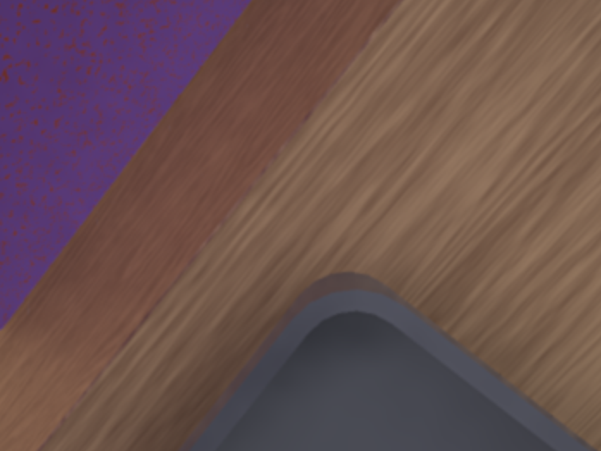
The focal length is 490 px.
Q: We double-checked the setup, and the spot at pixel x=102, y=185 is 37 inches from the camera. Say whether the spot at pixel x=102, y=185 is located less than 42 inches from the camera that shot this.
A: Yes
